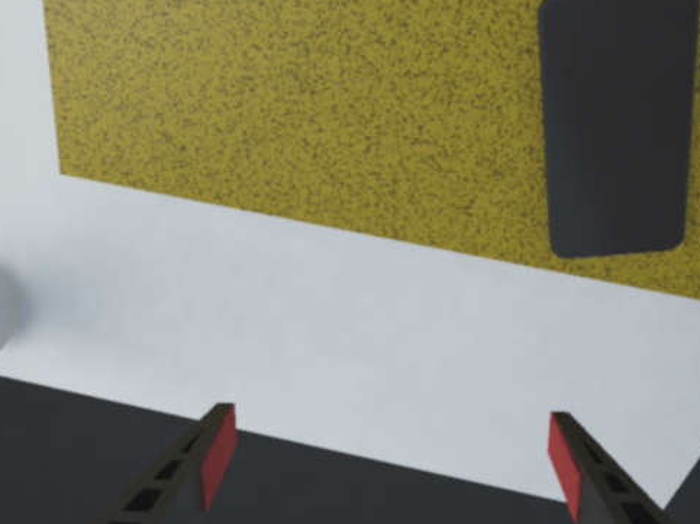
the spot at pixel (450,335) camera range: 45.5 cm
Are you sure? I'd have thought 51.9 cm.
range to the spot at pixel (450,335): 45.5 cm
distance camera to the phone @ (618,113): 34 cm
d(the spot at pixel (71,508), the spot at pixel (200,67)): 164.3 cm
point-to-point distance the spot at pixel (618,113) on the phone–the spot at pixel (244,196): 22 cm
